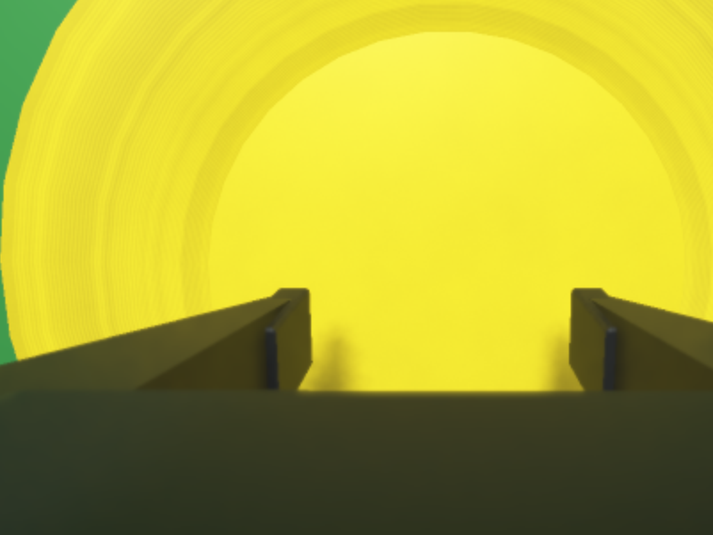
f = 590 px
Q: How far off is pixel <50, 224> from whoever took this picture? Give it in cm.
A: 18.7cm.
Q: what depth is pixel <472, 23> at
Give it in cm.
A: 17cm.
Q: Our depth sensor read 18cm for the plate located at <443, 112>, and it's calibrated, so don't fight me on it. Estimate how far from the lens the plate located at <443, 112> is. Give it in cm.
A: 18cm.
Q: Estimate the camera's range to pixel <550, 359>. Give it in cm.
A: 19.4cm.
